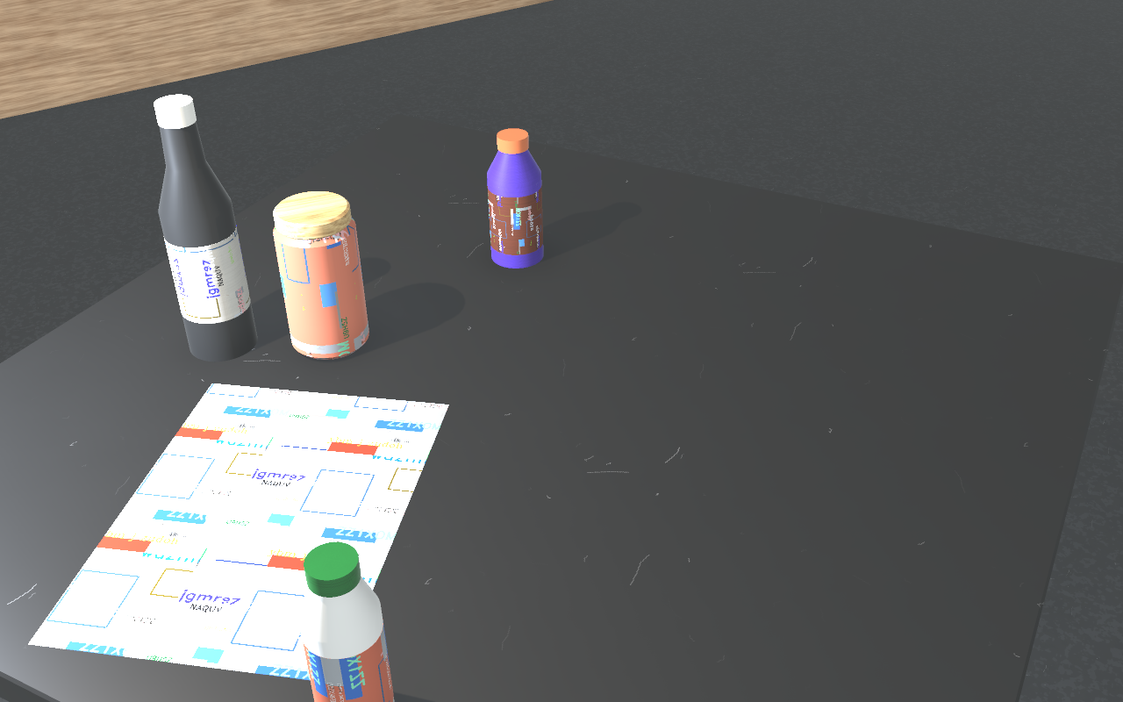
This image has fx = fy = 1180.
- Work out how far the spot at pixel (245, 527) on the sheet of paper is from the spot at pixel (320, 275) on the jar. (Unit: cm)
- 23.2 cm
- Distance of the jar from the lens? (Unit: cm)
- 99.2 cm
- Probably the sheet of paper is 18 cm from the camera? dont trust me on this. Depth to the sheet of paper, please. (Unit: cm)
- 86.6 cm
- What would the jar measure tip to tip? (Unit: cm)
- 14.5 cm
